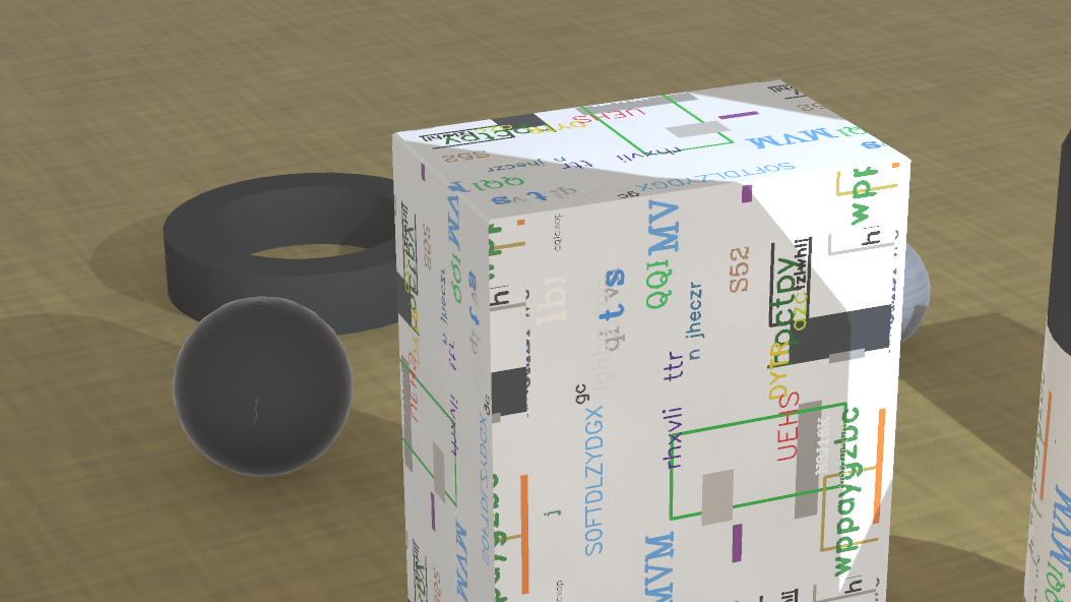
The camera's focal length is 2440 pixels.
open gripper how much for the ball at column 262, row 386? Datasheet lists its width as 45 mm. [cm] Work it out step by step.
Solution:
True size ≈ 4.5 cm (from the question)
There's nothing to calculate: the width is 4.5 cm.
